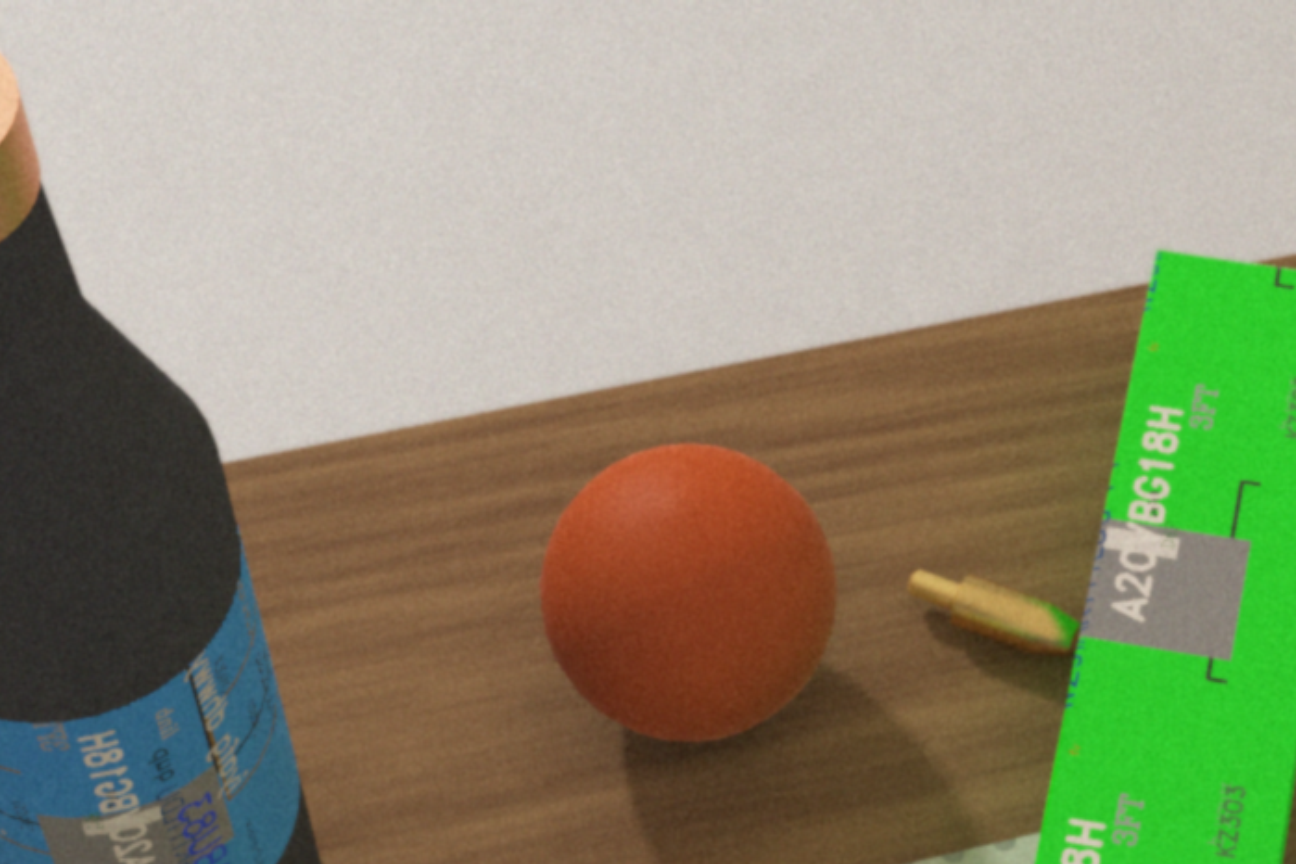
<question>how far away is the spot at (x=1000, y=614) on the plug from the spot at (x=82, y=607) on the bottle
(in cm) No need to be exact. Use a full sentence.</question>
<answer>In the real scene, the spot at (x=82, y=607) on the bottle and the spot at (x=1000, y=614) on the plug are separated by 22 centimeters, point to point.</answer>
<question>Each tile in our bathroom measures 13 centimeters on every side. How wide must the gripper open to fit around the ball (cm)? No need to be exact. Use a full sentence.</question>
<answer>Width-wise, the ball comes in at 6 centimeters.</answer>
